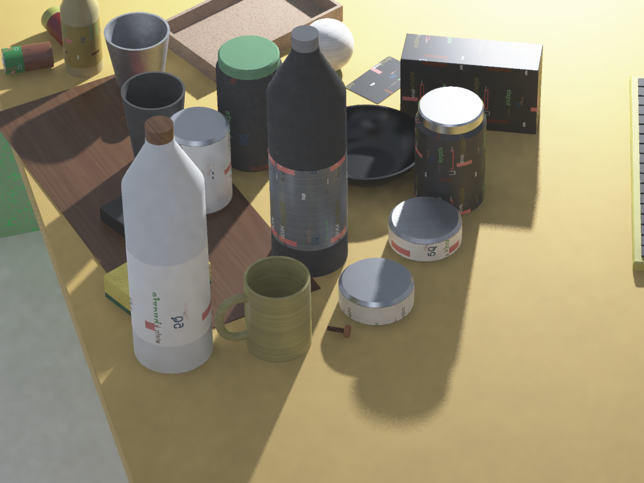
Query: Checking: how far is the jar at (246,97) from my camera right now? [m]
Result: 3.22 m.
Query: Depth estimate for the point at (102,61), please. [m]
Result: 3.46 m.
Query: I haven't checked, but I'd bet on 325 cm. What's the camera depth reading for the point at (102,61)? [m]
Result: 3.46 m.
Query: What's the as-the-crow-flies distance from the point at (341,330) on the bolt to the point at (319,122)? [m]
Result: 0.24 m.
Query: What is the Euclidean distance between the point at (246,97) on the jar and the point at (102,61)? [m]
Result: 0.31 m.
